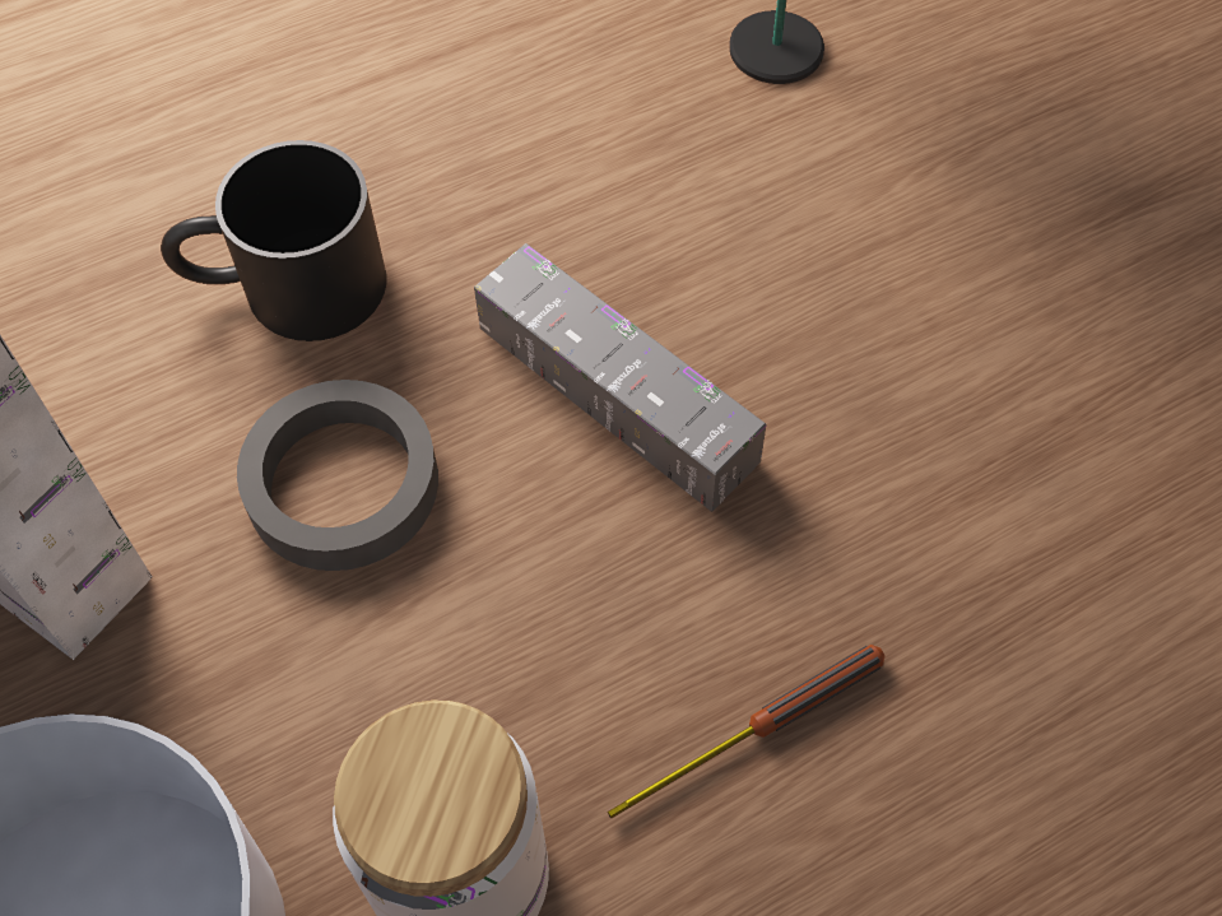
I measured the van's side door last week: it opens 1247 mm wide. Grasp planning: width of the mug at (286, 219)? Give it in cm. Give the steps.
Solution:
Depth ≈ 85.4 cm
Opposite edges: (224, 176), (364, 319)
Apparent span = sqrt((364 - 224)^2 + (319 - 176)^2) = 200 px
Focal length ≈ 1530 px
Physical span = depth * apparent span / focal length = 85.4 * 200 / 1530 = 11.2 cm
